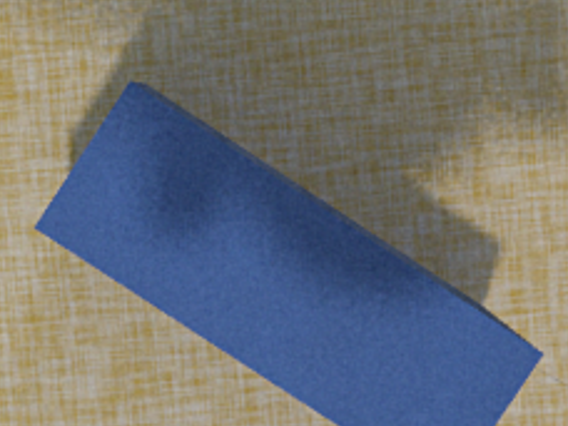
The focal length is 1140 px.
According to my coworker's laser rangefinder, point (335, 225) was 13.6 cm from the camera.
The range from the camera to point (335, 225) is 13.6 cm.
